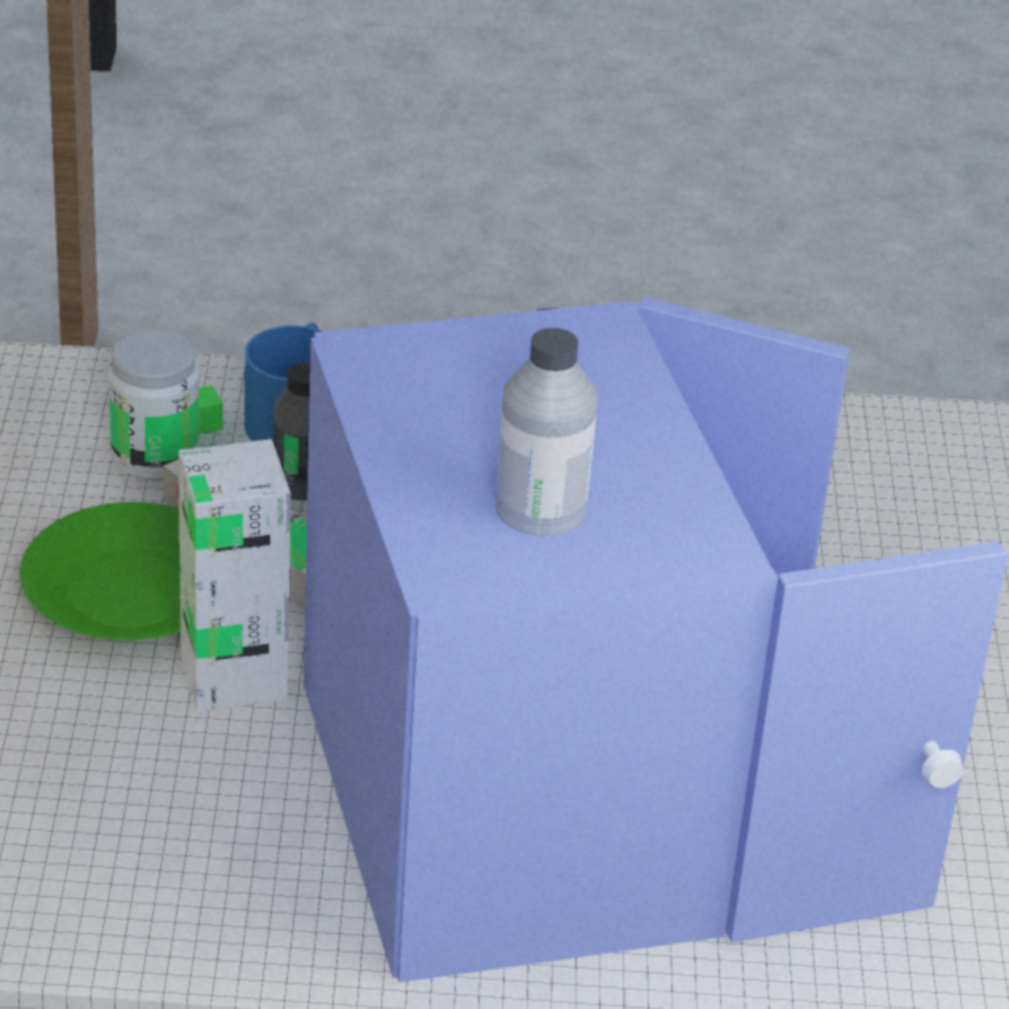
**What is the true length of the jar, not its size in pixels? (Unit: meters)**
~0.13 metres

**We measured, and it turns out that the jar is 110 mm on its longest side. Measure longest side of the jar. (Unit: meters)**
0.11 metres

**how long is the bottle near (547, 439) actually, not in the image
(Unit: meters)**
~0.12 metres

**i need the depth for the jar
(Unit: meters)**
~2.13 metres

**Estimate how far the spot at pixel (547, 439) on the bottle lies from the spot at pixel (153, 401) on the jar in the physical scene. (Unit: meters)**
~0.56 metres

